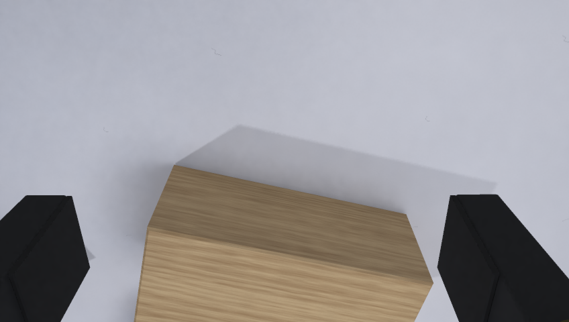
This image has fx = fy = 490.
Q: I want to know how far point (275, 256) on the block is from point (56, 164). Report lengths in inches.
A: About 5 inches
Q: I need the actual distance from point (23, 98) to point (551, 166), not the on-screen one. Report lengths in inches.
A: About 10.4 inches
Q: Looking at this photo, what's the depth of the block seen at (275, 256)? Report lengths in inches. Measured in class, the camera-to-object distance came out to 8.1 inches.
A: 8.1 inches
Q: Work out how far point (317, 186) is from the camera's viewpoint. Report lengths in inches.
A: About 10.1 inches
